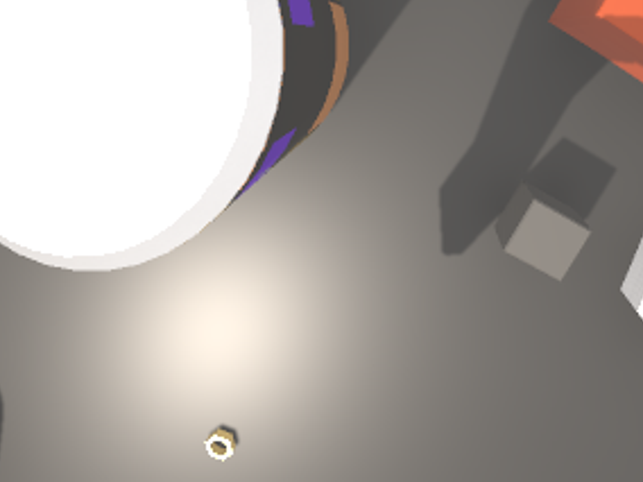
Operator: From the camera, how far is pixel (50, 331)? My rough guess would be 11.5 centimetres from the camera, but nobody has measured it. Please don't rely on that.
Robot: 25.1 centimetres
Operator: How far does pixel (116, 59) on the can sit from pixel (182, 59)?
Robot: 1.1 centimetres
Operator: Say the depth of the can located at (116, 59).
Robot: 10.6 centimetres
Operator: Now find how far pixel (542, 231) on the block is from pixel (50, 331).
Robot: 18.1 centimetres
